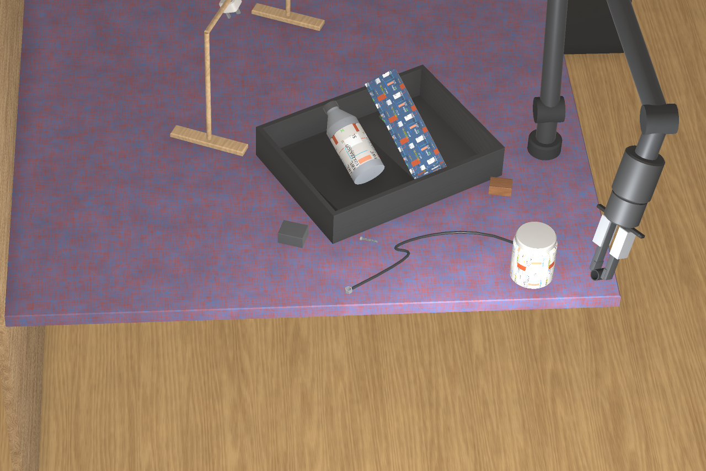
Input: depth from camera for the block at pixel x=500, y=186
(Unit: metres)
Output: around 4.14 metres
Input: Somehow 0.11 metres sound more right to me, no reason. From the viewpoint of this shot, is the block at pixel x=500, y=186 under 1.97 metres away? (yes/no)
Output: no
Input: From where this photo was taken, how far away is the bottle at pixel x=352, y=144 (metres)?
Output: around 4.08 metres
